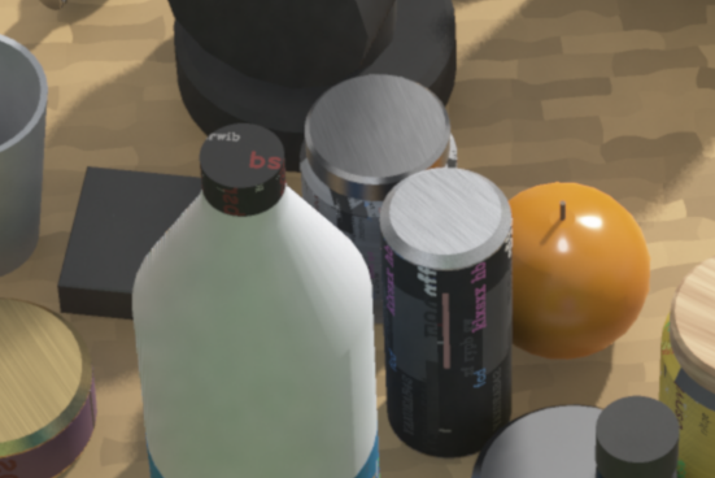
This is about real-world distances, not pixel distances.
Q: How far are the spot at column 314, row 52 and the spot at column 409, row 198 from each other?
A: 15 cm.
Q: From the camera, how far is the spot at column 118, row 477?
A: 187 cm.
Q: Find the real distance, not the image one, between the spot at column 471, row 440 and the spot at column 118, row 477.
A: 15 cm.
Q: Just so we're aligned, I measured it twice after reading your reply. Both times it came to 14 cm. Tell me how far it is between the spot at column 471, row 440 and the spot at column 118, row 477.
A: 14 cm.
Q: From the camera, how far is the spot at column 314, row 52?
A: 179 cm.
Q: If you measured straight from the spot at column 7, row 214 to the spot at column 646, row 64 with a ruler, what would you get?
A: 29 cm.
